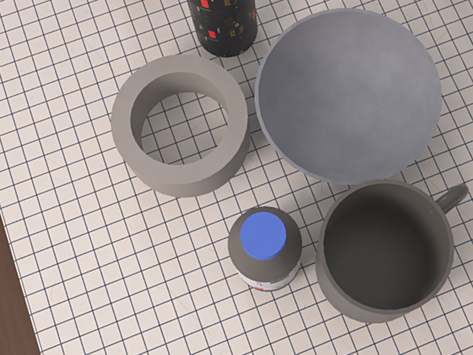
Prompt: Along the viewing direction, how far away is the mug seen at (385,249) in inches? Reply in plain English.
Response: The depth at the mug seen at (385,249) is 24.9 inches.

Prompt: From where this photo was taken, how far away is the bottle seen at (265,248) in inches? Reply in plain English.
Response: The bottle seen at (265,248) sits 20.4 inches from the camera.

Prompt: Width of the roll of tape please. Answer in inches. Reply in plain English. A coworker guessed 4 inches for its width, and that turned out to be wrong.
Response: The width of the roll of tape is 4.1 inches.

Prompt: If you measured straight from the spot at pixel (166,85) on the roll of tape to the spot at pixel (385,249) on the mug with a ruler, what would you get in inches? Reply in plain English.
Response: A straight line from the spot at pixel (166,85) on the roll of tape to the spot at pixel (385,249) on the mug would be 8.7 inches long.

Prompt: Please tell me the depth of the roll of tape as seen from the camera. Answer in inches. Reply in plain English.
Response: The distance between the lens and the roll of tape is 25.5 inches.

